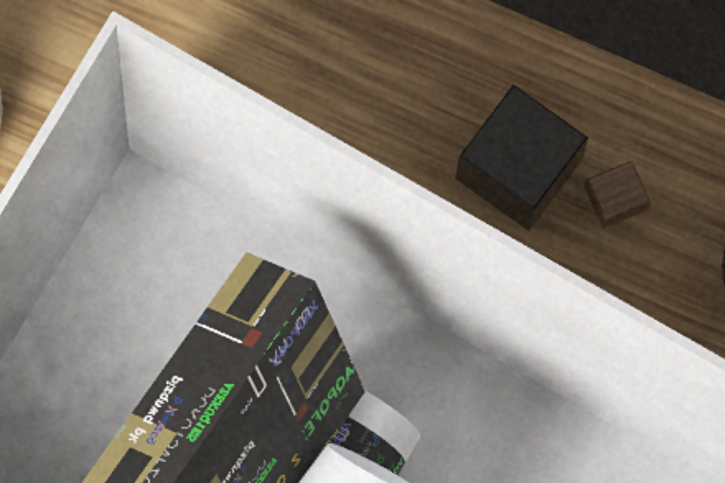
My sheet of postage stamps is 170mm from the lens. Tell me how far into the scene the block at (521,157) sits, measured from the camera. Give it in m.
About 2.25 meters from the camera.

